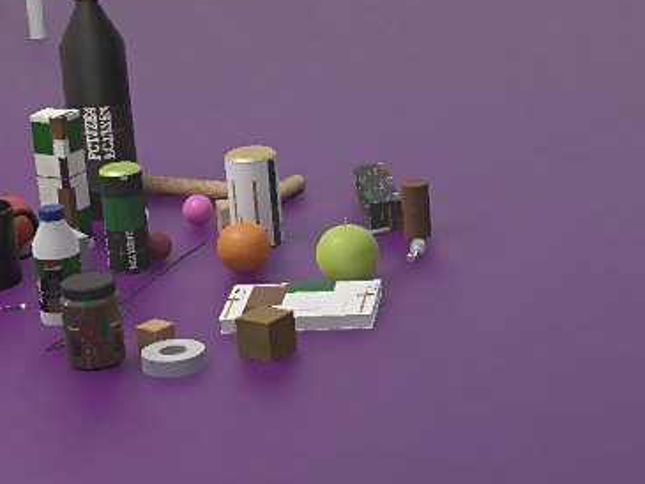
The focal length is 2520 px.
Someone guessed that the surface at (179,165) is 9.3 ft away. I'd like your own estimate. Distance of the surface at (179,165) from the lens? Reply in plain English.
It's 11.8 ft away.
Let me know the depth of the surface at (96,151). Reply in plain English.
It's about 11 ft away.
